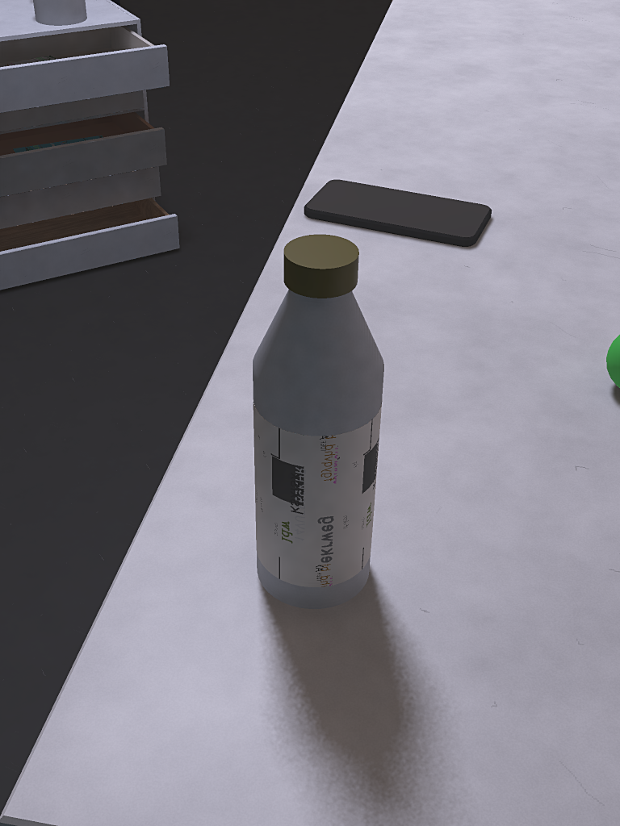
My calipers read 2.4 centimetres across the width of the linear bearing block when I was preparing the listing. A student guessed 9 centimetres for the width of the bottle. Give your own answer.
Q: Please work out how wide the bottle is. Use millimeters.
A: 54 millimetres
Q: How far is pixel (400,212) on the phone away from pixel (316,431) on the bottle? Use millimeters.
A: 449 millimetres
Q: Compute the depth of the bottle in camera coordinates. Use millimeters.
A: 406 millimetres
